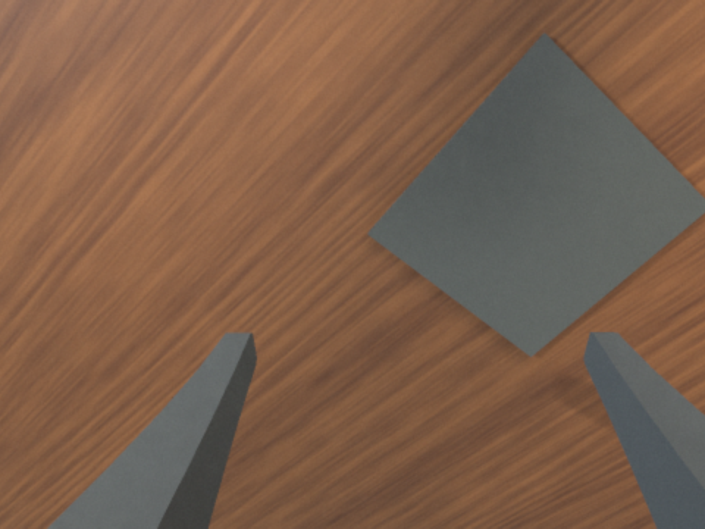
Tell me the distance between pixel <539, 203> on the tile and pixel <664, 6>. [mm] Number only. 72
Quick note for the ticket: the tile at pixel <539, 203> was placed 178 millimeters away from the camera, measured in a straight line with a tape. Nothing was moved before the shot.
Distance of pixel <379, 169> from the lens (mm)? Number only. 180
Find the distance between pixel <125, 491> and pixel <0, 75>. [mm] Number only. 155
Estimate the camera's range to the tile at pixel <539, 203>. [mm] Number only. 178
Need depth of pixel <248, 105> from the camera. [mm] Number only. 174
